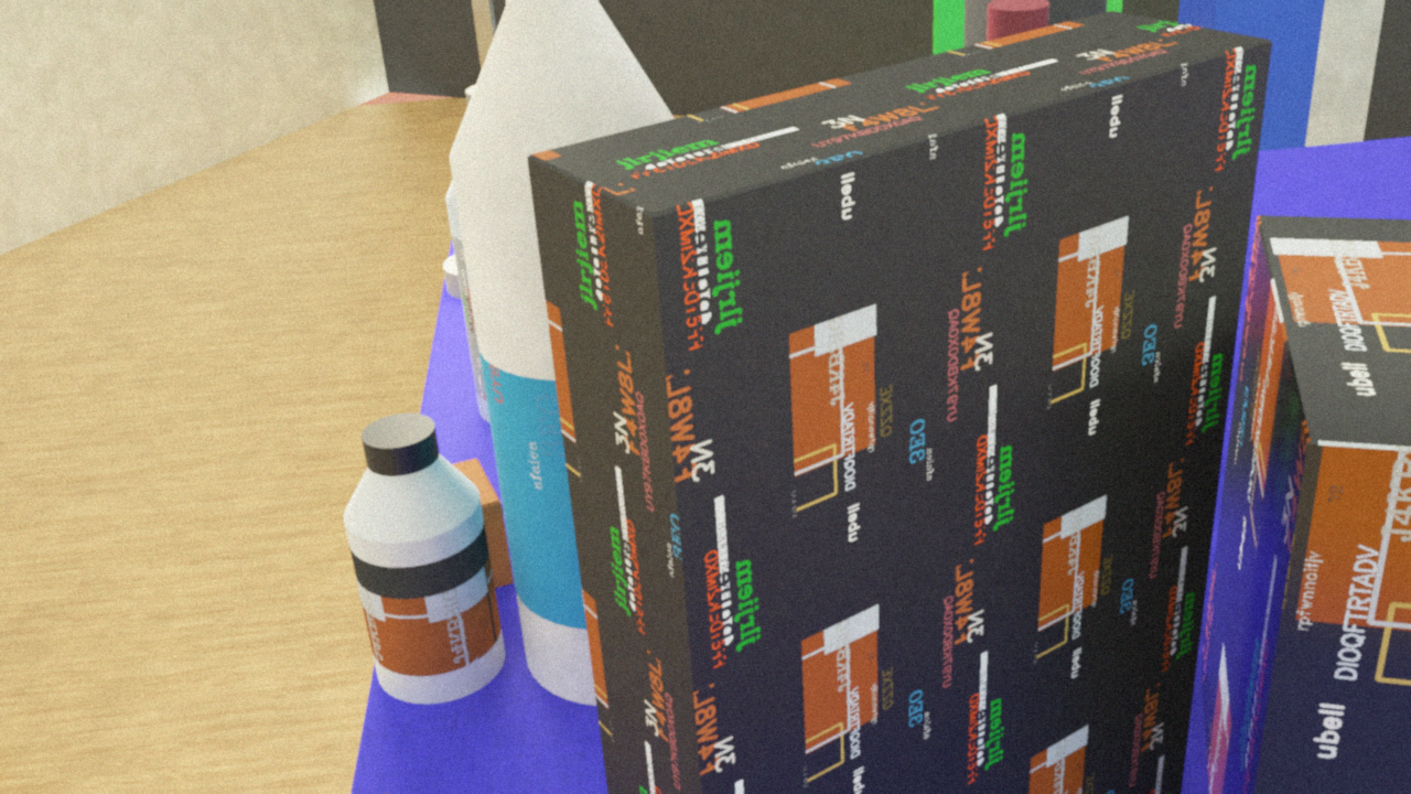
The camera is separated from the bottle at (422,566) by 22 in.
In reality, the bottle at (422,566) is 2 in wide.
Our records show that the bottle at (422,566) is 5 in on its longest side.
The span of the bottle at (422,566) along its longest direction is 5 in.
